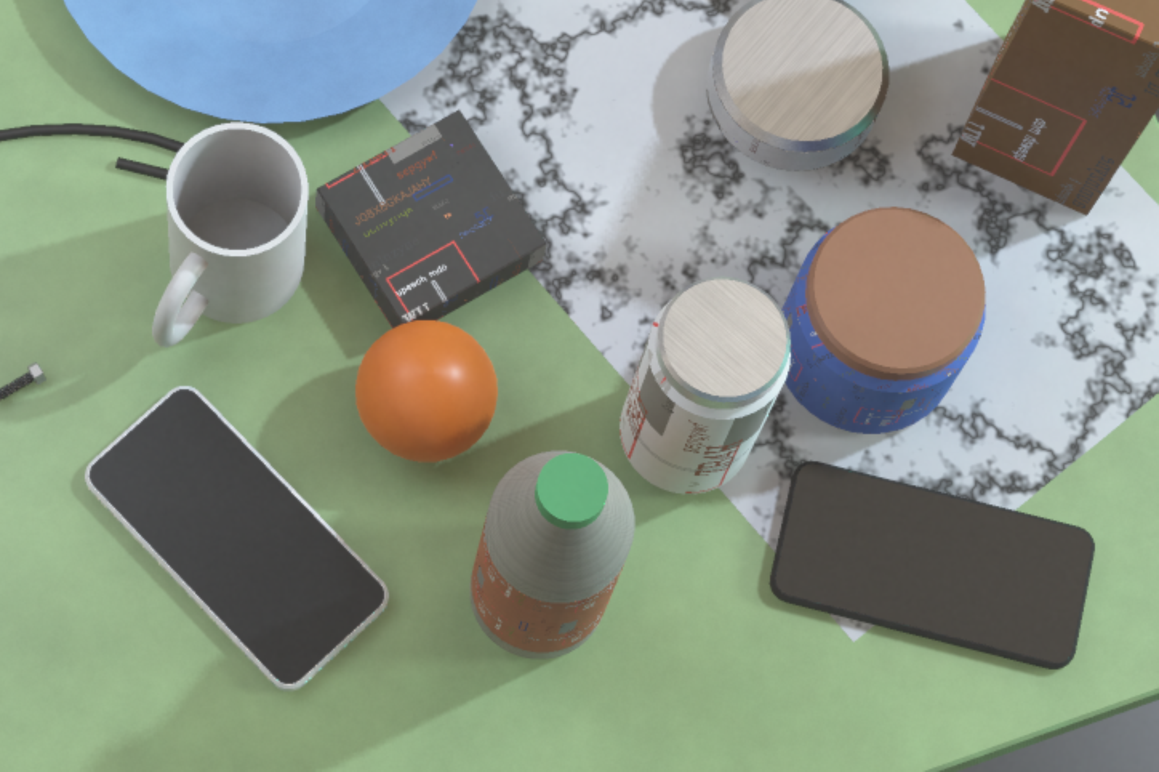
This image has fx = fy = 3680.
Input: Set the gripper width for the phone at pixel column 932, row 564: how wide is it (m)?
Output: The phone at pixel column 932, row 564: about 0.07m.
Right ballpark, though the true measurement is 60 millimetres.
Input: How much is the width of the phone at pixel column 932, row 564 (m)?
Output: 0.06m wide.
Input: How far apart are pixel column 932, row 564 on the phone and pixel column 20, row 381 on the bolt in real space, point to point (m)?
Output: 0.38m
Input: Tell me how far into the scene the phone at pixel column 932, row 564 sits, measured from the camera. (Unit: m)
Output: The camera is 1.49m from the phone at pixel column 932, row 564.
